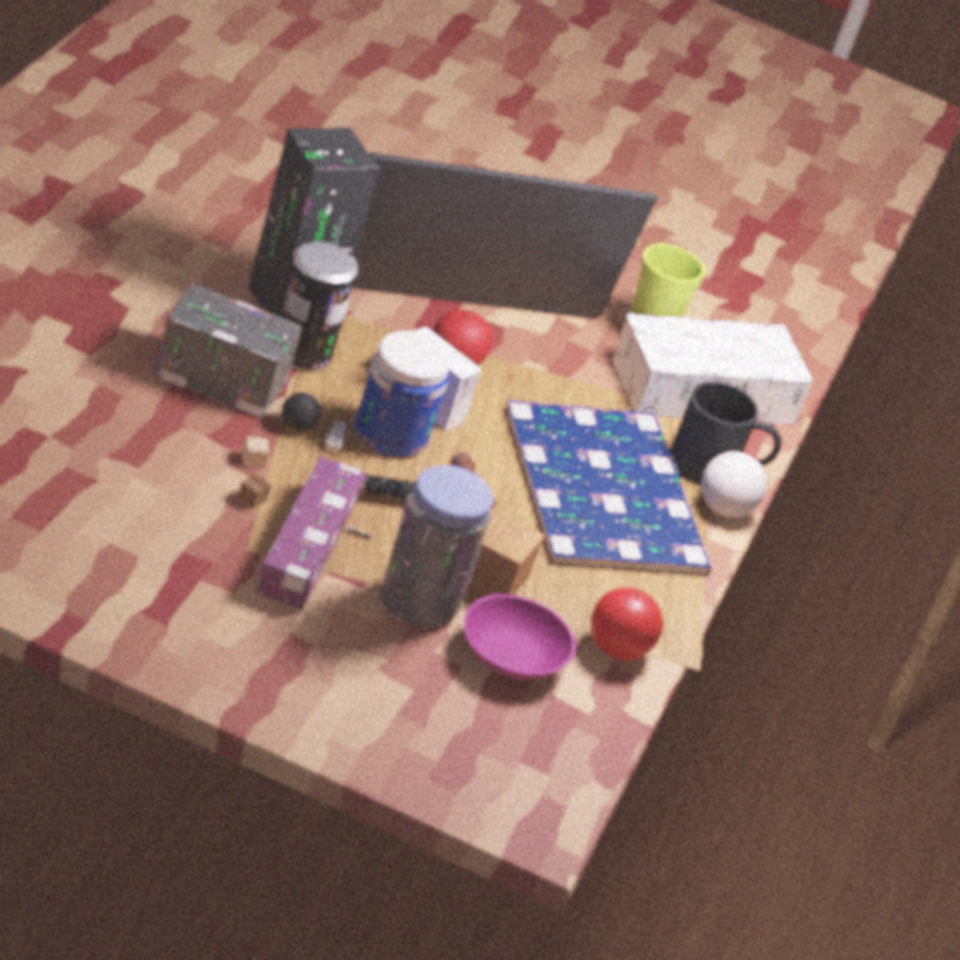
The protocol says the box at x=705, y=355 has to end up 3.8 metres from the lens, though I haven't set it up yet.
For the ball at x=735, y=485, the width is 0.06 metres.
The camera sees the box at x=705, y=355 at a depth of 2.88 metres.
